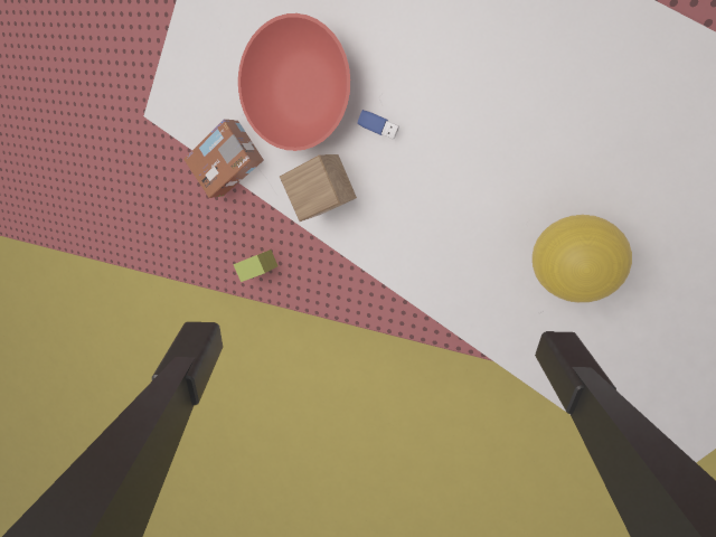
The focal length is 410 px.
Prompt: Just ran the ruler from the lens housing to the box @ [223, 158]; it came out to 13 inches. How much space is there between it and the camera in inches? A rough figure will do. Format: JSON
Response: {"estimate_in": 13}

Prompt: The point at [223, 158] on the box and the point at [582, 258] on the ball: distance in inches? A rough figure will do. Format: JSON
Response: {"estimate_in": 11}

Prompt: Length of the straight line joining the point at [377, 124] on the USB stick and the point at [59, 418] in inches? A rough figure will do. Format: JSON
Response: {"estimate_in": 69}

